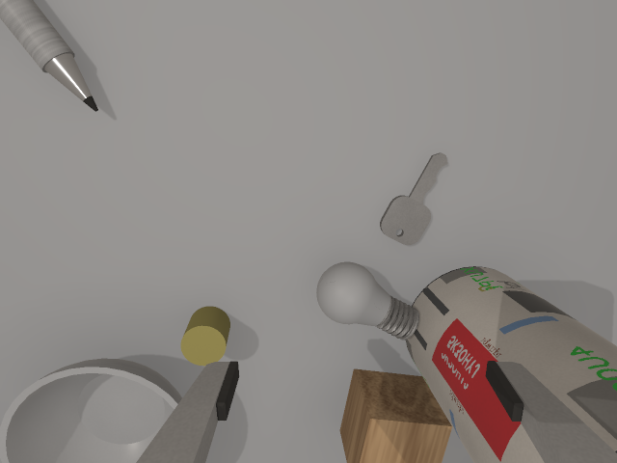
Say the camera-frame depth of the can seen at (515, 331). 14.8 centimeters.
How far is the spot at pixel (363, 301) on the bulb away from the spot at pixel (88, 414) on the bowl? 15.2 centimeters.
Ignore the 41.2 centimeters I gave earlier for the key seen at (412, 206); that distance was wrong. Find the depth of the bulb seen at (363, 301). 18.1 centimeters.
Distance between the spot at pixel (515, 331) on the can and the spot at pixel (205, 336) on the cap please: 12.6 centimeters.
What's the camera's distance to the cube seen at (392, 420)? 18.5 centimeters.
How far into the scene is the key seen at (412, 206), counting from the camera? 19.8 centimeters.
